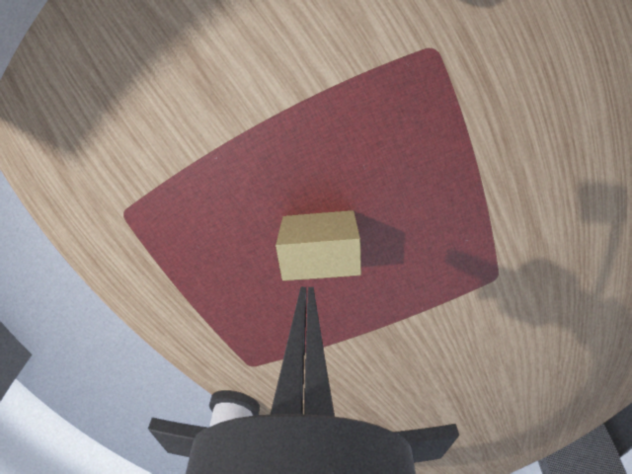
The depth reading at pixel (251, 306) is 15 inches.
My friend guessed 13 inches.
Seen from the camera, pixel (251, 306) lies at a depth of 15 inches.
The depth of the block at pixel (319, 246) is 10 inches.
